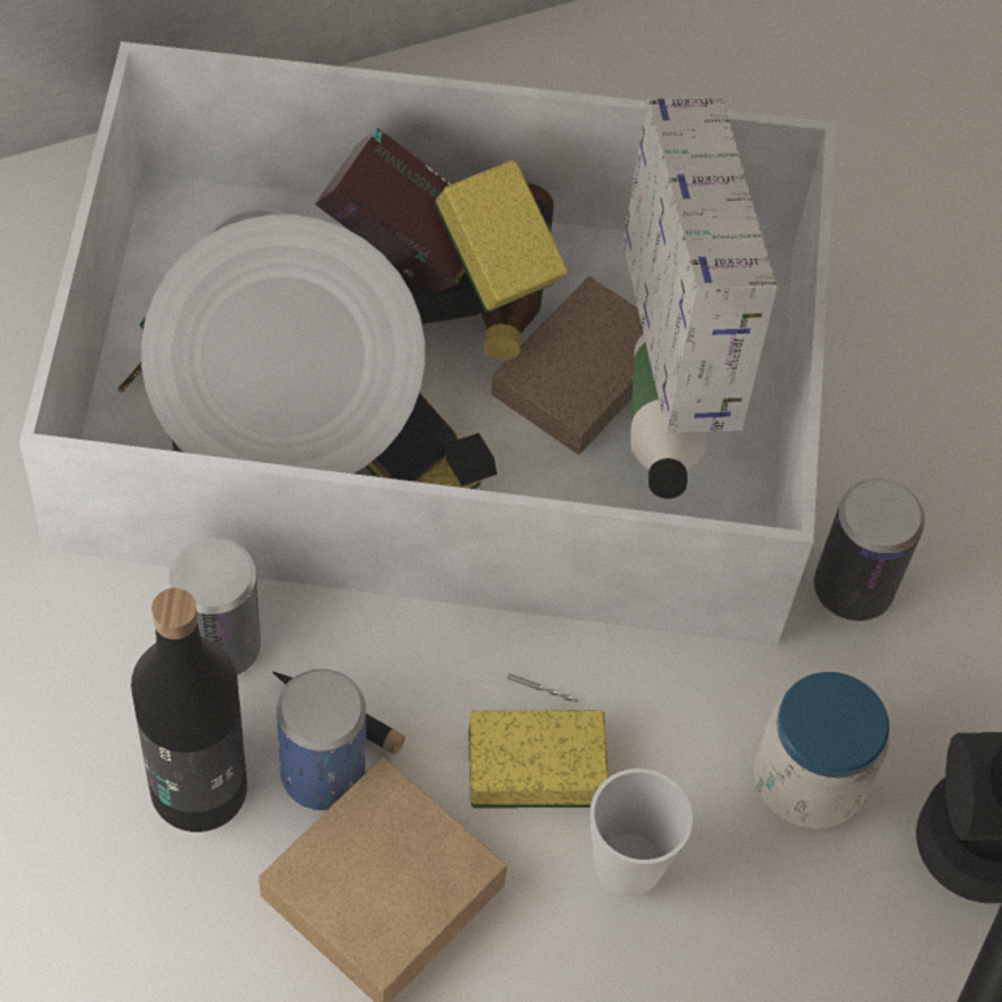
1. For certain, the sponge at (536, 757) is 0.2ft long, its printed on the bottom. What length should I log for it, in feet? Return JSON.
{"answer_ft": 0.2}
